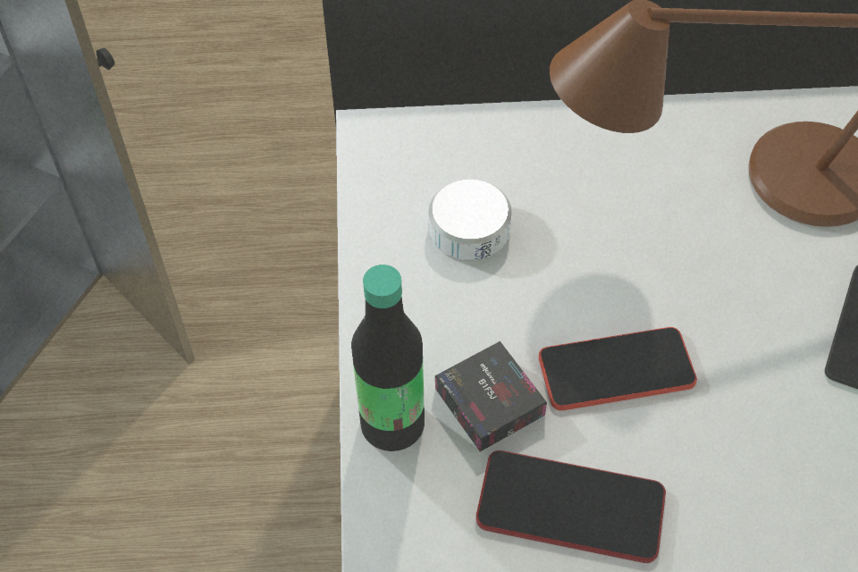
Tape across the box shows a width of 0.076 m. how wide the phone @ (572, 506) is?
0.076 m
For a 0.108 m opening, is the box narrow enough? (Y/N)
Y
